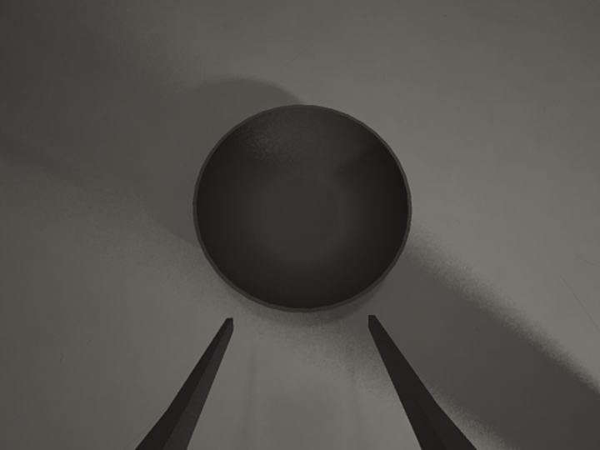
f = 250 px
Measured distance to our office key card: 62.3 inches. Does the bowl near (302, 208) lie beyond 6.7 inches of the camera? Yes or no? yes
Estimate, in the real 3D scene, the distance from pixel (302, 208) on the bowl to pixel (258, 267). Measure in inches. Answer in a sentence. I'd say 2.8 inches.
